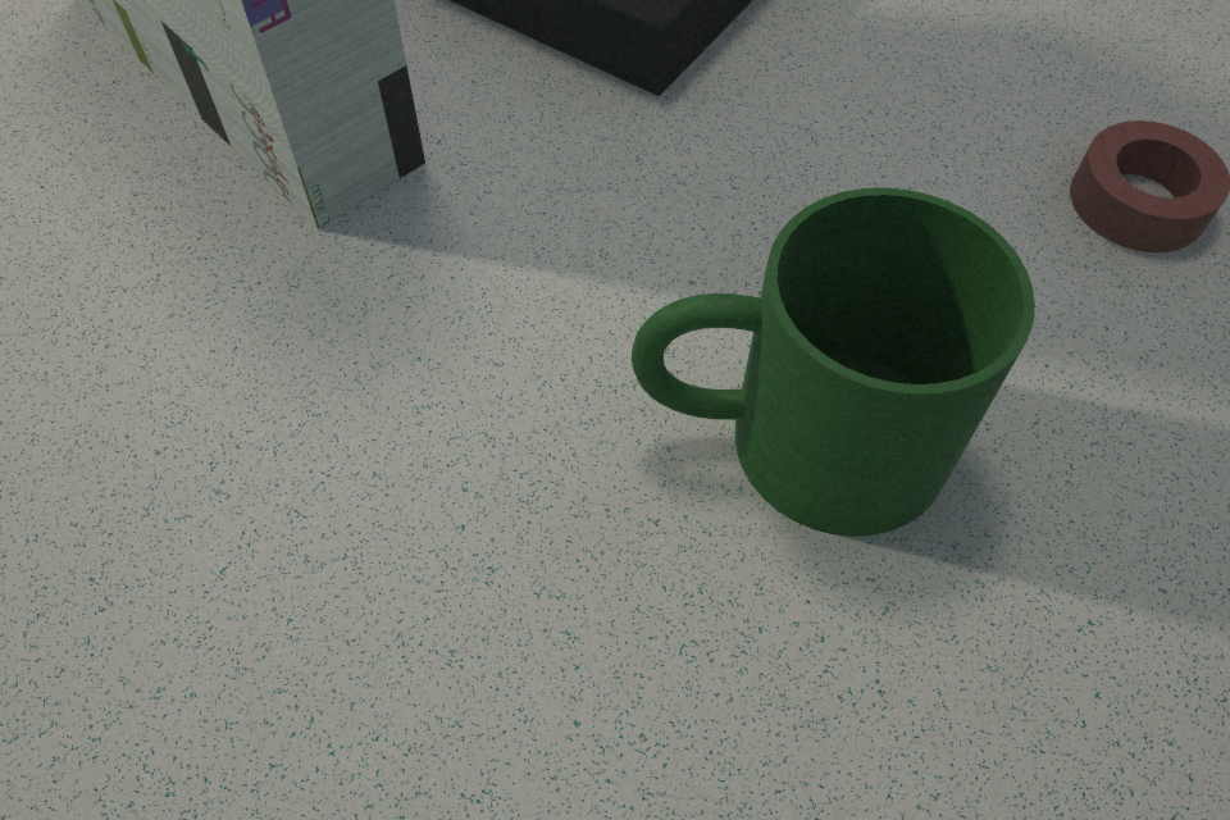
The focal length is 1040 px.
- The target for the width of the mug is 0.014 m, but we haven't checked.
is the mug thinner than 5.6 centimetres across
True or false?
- false
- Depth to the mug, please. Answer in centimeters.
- 35.4 centimetres
